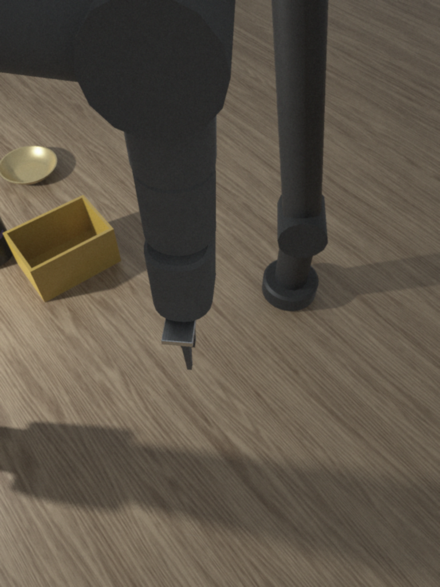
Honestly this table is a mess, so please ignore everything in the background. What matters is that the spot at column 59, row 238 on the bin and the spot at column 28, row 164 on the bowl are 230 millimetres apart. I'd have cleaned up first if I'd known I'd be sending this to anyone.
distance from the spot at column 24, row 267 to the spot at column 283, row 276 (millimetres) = 397
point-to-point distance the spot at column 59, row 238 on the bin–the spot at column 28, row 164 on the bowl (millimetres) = 230
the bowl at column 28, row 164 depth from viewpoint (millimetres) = 978
